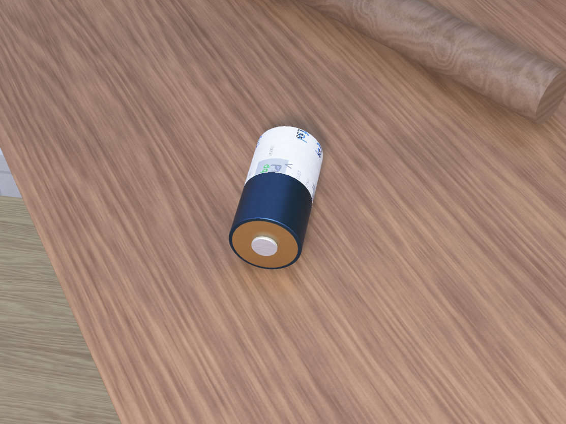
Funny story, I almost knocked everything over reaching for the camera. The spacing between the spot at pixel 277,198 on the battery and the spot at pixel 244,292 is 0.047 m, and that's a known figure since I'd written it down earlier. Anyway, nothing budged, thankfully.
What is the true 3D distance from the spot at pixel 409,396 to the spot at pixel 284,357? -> 0.057 m.
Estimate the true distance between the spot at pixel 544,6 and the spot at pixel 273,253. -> 0.294 m.
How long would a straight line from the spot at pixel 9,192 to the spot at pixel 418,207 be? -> 0.235 m.
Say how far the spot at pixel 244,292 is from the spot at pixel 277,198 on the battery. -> 0.047 m.
